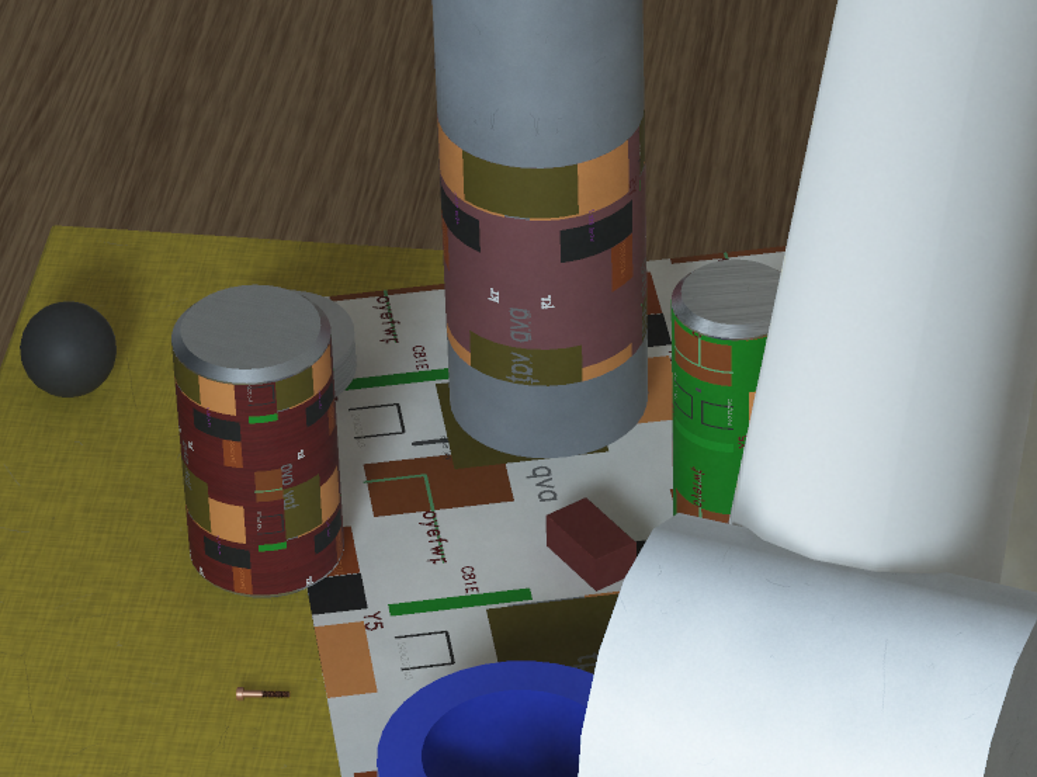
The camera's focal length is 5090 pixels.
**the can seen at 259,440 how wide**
around 0.07 meters

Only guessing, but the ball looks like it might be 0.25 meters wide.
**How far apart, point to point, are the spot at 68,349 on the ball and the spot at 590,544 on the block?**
around 0.26 meters

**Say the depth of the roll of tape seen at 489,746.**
around 2.05 meters

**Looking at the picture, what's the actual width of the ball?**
around 0.04 meters

